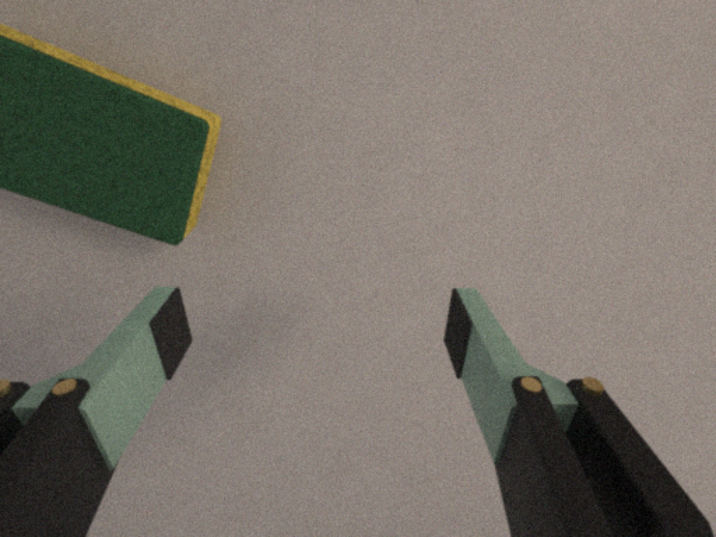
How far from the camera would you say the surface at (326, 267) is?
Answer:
Close to 20.6 cm.
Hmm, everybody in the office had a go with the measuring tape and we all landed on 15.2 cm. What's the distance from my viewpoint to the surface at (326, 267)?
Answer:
From what you told me, 15.2 cm.
